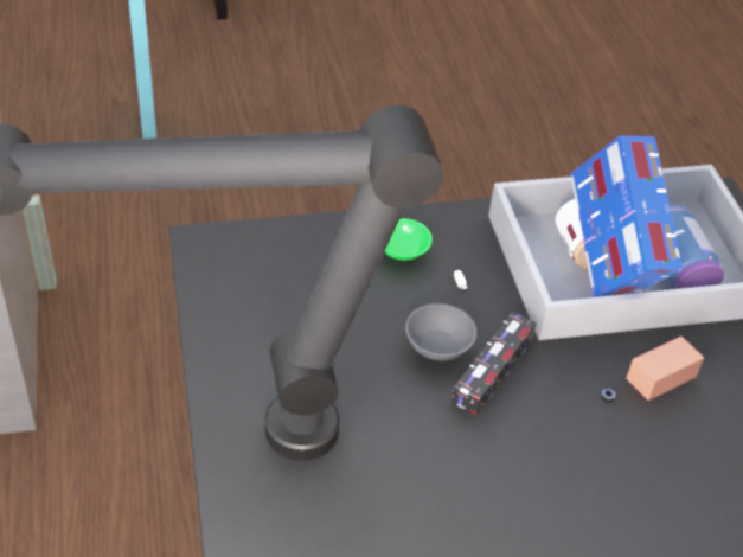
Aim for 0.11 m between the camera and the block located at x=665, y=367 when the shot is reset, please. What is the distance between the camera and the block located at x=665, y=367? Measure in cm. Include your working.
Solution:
Actual span ≈ 11.1 cm
Edges: (632, 383), (697, 352)
Span in the image = √((697 - 632)² + (383 - 352)²) = 72 px
Focal length ≈ 1130 px
Distance from the camera = focal length × actual span / span in the image = 1130 × 11.1 / 72 = 174.2 cm
